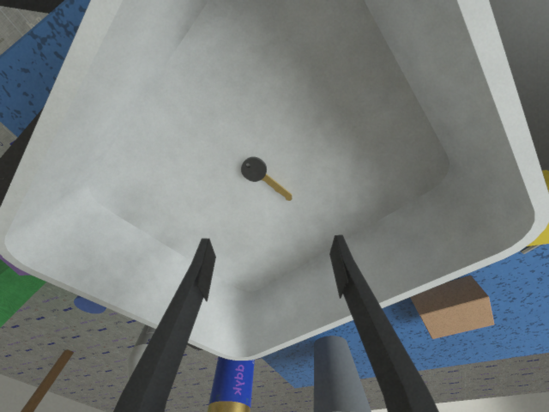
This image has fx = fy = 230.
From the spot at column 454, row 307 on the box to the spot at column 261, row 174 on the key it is 265 mm.
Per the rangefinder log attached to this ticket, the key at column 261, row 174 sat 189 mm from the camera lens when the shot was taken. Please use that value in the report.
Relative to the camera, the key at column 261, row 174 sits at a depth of 189 mm.
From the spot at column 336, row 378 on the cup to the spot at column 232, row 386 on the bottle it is 139 mm.
